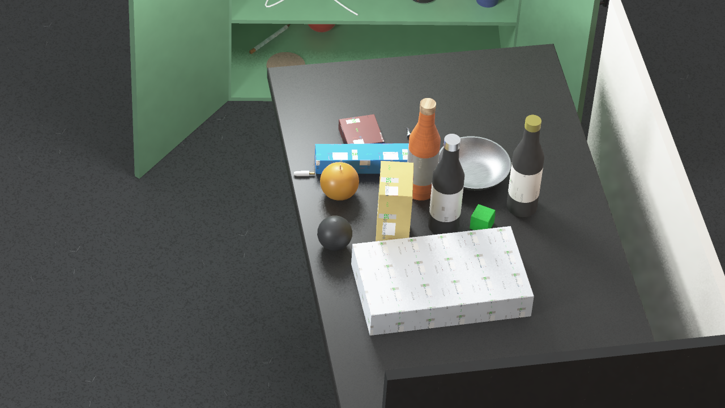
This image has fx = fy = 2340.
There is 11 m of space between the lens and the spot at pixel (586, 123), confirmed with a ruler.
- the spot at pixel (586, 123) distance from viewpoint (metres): 11
